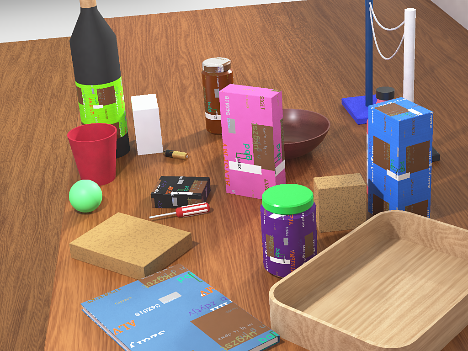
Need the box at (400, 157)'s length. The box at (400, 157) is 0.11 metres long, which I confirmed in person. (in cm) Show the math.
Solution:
Real size = 11.0 cm (as stated)
Answer: 11.0 cm
